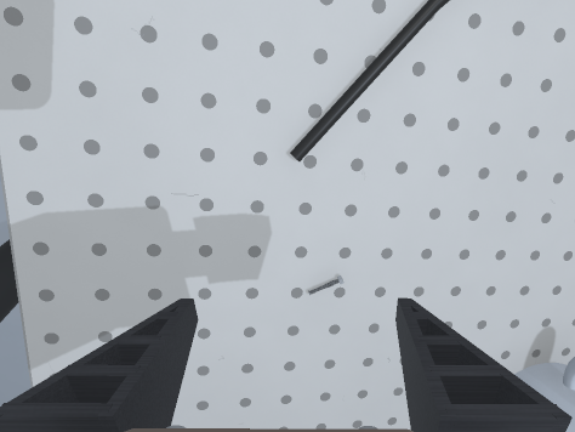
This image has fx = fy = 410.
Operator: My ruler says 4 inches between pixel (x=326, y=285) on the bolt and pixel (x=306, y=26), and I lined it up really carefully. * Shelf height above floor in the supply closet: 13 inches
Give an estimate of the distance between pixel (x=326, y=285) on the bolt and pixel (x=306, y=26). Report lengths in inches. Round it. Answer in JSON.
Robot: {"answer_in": 4}
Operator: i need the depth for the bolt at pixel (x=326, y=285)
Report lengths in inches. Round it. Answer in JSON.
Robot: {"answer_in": 7}
